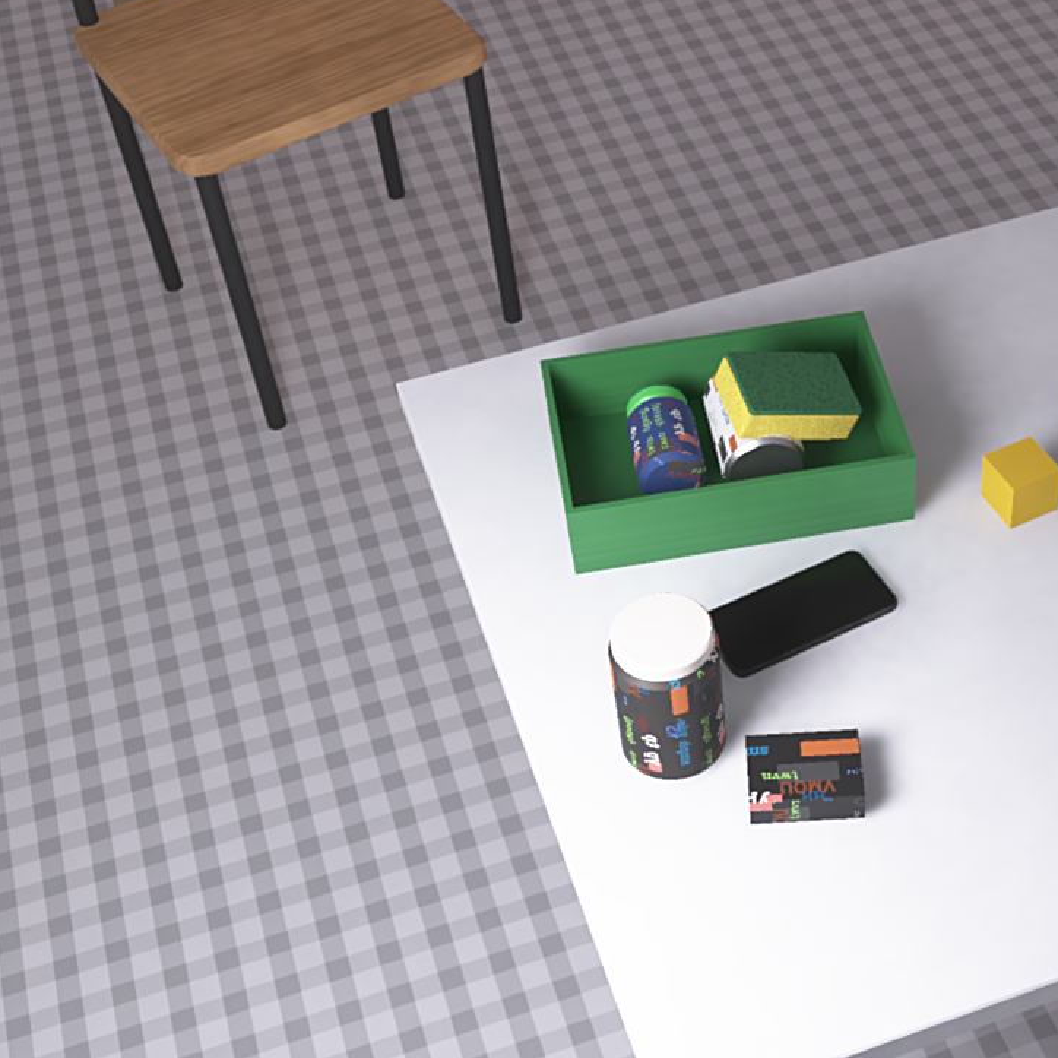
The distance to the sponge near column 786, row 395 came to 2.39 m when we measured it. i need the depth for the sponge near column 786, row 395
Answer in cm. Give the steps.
Distance from the camera: about 239.0 cm (given)
No estimate is needed, so the answer is 239.0 cm.
